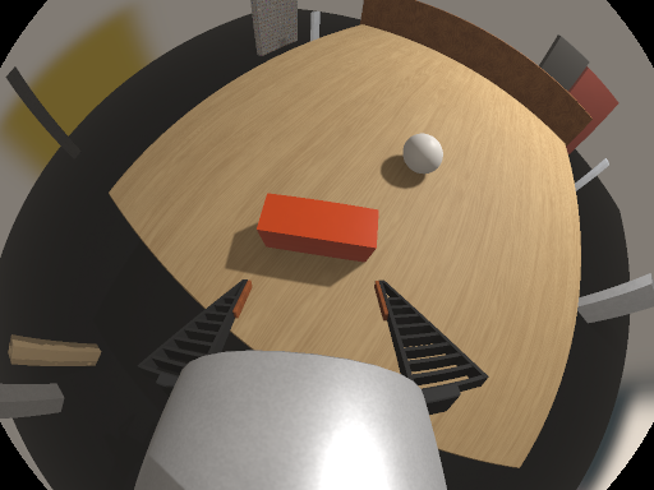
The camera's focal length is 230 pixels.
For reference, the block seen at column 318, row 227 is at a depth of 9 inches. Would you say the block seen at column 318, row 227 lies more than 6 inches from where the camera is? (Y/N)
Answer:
Y.
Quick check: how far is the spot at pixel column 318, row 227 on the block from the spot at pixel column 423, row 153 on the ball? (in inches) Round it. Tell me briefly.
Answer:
I get 7 inches.
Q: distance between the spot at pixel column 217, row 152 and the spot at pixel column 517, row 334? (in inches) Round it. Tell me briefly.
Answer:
It comes to 22 inches.
